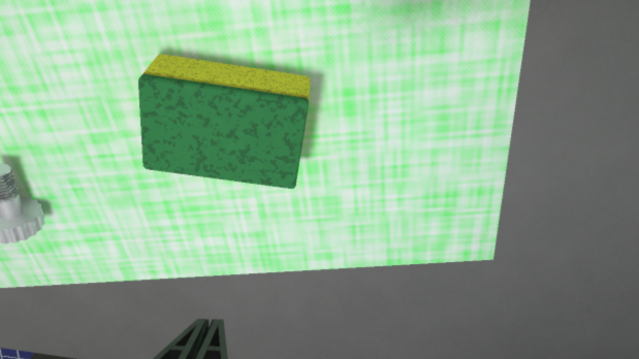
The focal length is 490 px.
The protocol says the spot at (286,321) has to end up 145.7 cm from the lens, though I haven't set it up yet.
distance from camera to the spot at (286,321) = 43.7 cm.
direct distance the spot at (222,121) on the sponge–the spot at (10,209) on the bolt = 17.5 cm.
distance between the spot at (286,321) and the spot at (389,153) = 19.1 cm.
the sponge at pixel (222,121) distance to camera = 28.2 cm.
